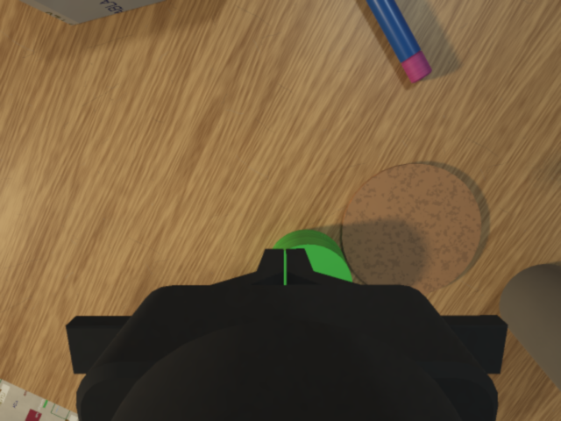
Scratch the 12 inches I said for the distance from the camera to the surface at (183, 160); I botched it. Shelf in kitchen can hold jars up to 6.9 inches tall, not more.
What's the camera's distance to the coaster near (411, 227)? 9.4 inches
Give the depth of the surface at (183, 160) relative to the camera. 9.3 inches
